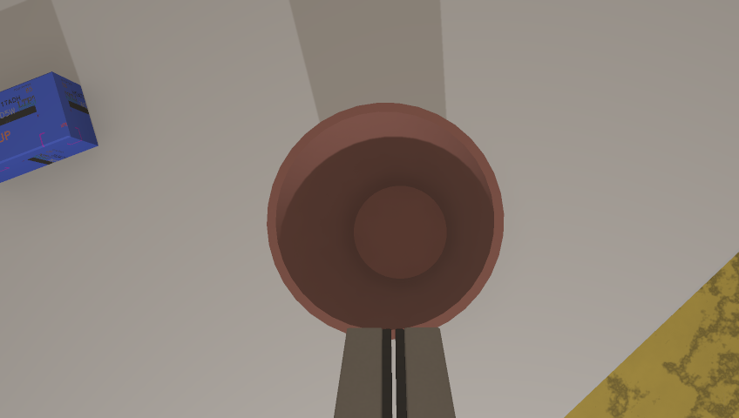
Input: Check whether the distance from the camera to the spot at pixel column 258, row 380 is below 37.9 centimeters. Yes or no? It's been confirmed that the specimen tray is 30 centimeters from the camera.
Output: yes
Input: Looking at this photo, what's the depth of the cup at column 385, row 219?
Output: 29.1 centimeters
